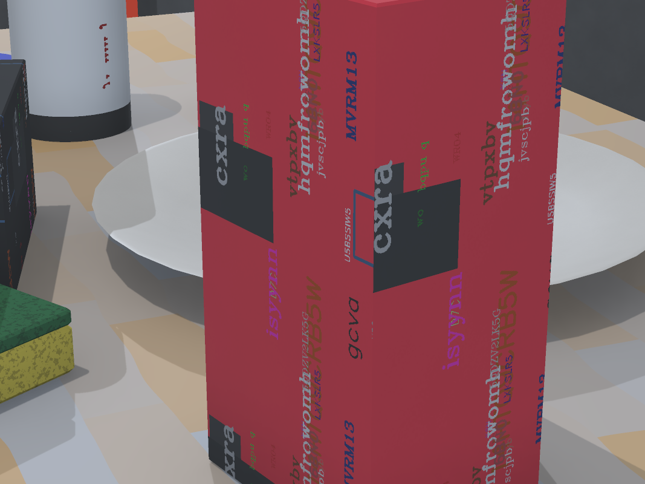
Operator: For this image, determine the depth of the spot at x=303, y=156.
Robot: Roughly 401 mm.
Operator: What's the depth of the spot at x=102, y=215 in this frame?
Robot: Roughly 646 mm.
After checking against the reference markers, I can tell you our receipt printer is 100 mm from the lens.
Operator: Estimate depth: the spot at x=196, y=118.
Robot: Roughly 879 mm.
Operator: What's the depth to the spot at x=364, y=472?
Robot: Roughly 409 mm.
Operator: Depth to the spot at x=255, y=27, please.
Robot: Roughly 407 mm.
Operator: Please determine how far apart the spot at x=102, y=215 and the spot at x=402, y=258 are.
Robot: Roughly 282 mm.
